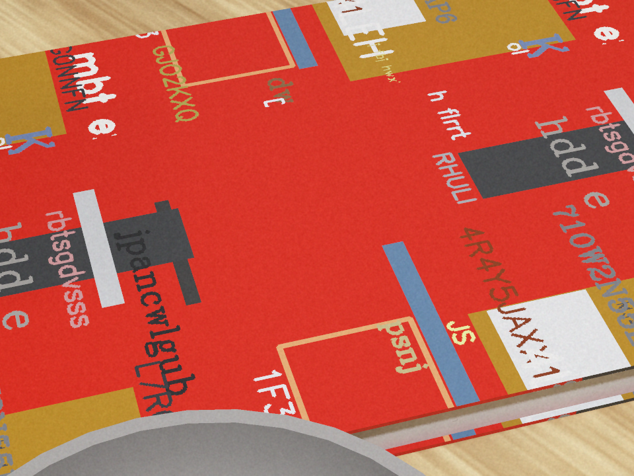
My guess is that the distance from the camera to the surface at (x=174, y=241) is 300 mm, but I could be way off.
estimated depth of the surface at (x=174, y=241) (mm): 320
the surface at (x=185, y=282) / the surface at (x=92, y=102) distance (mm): 67
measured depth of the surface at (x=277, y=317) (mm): 304
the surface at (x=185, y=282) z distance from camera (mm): 311
